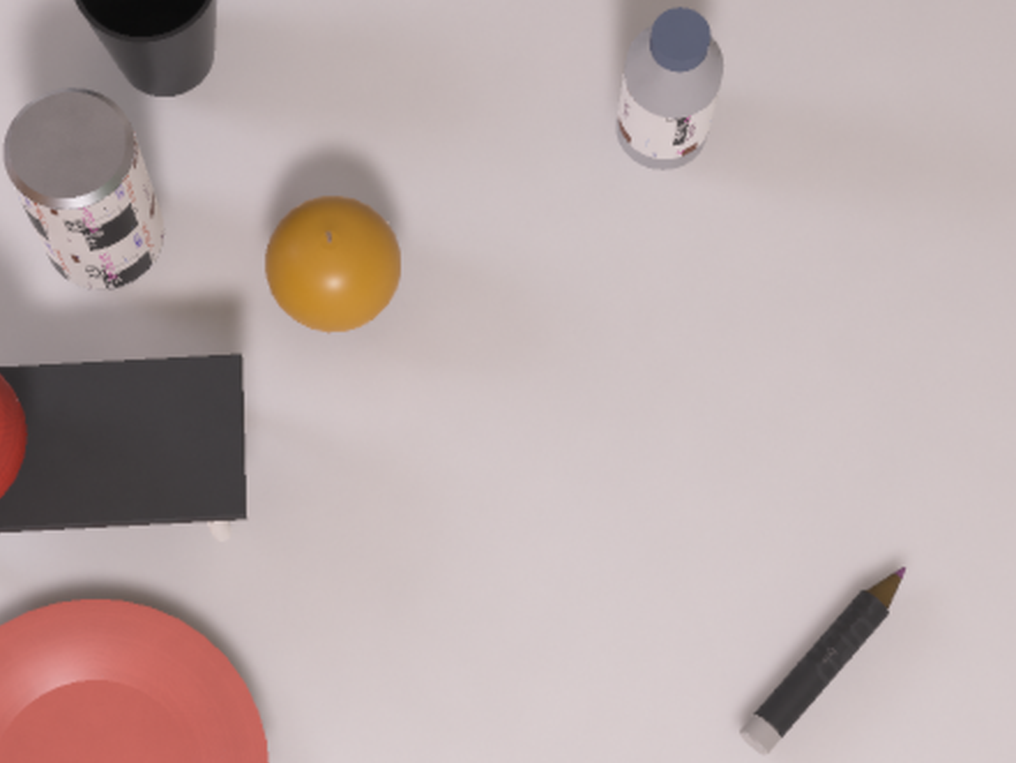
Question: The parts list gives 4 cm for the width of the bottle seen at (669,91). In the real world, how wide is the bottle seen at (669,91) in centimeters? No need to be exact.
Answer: 4 cm.

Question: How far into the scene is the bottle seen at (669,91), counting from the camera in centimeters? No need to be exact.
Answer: 91 cm.

